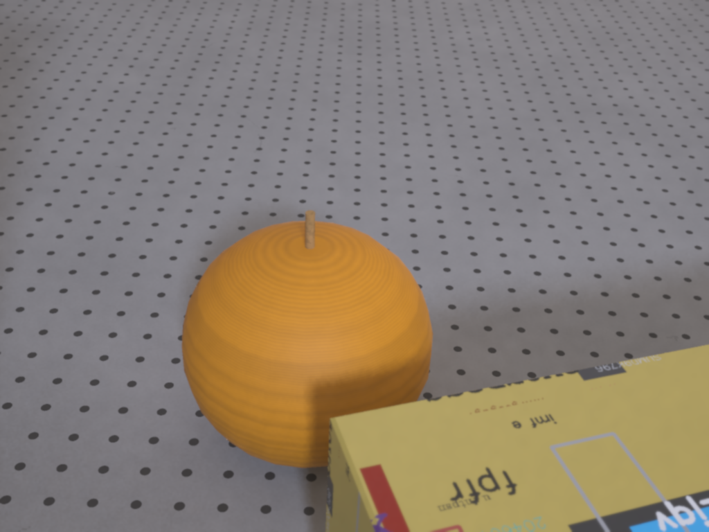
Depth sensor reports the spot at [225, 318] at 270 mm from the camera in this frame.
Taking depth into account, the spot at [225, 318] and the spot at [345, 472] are 81 mm apart.
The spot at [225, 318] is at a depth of 270 mm.
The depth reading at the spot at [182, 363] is 354 mm.
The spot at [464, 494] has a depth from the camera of 197 mm.
